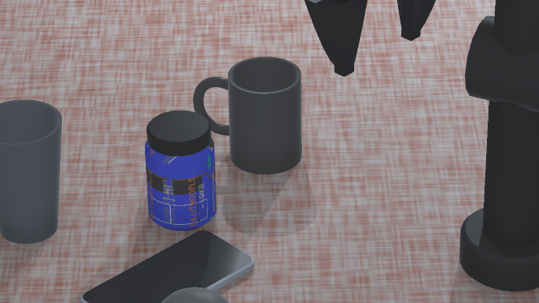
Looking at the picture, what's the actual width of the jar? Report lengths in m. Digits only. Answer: 0.06
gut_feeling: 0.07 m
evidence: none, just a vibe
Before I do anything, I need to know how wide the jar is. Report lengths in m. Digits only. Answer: 0.06
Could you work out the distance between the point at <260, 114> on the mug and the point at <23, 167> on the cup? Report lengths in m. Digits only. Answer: 0.23
